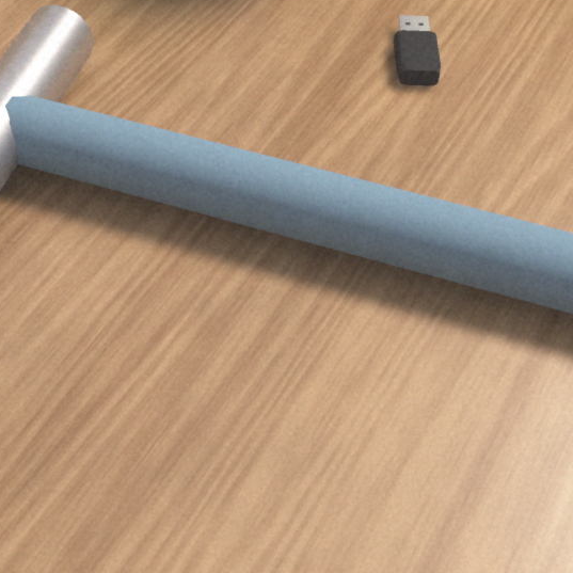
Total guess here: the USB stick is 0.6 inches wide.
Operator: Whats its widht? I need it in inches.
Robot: 0.7
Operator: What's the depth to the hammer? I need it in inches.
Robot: 14.7
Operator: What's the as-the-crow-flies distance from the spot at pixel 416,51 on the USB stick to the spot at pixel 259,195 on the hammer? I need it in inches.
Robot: 4.4
